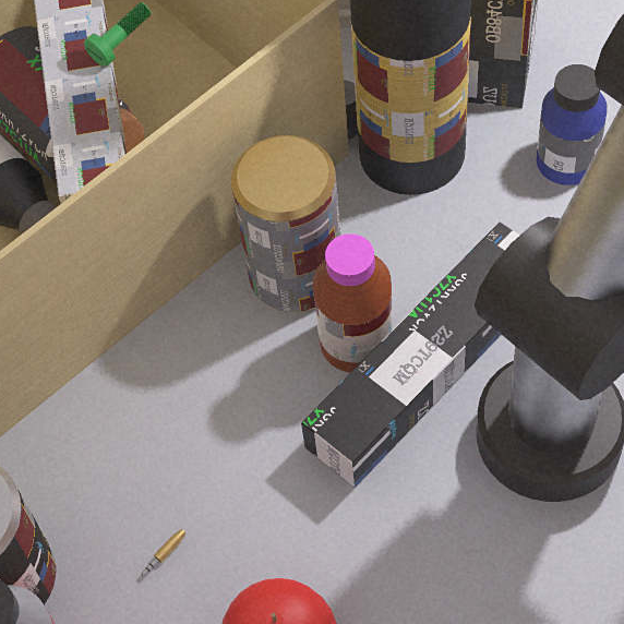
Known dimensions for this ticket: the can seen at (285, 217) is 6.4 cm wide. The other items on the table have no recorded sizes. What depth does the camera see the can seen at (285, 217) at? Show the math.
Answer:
Real span = 6.4 cm (your figure)
Endpoints: (239, 228), (339, 218)
Span in the image = sqrt((339 - 239)^2 + (228 - 218)^2) = 100 px
Focal length: about 1550 px
Distance from the camera = focal length * real span / span in the image = 1550 * 6.4 / 100 = 99.2 cm
